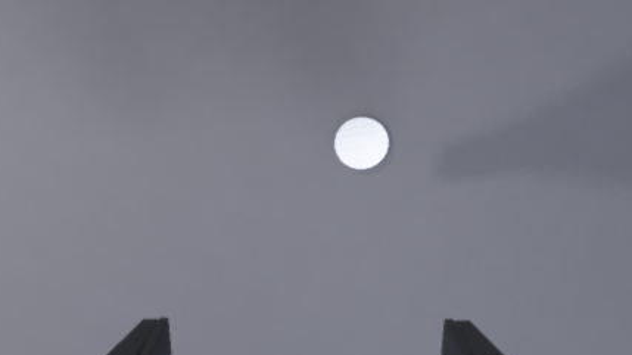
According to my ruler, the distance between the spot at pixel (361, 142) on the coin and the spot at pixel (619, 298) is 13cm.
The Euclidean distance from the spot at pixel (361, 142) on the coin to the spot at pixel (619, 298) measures 13cm.
